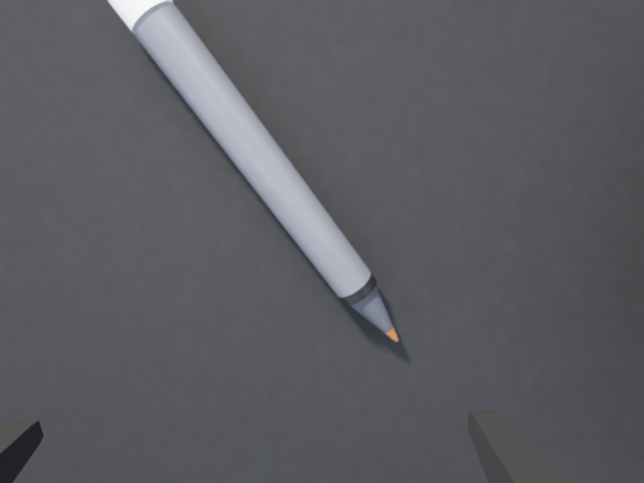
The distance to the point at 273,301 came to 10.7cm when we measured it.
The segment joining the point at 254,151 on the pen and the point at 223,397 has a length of 7.6cm.
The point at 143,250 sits 10.2cm from the camera.
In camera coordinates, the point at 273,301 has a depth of 10.7cm.
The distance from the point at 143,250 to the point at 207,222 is 1.9cm.
